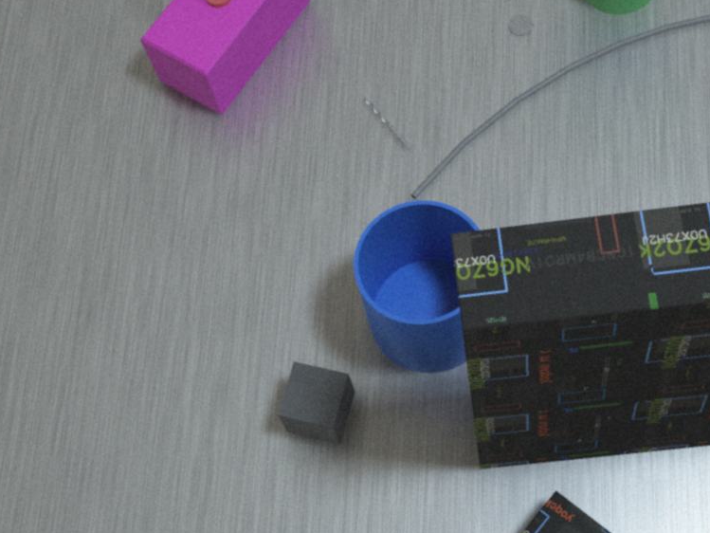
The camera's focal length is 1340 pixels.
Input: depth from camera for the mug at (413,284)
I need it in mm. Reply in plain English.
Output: Close to 992 millimeters.
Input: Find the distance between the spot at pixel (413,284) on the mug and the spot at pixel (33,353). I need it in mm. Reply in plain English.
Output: Roughly 291 millimeters.
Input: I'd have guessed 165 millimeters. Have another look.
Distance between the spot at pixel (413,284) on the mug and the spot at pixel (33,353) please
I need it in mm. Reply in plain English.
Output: Estimated: 291 millimeters.
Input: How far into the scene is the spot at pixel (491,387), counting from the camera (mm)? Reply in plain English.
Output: I'd estimate 773 millimeters.
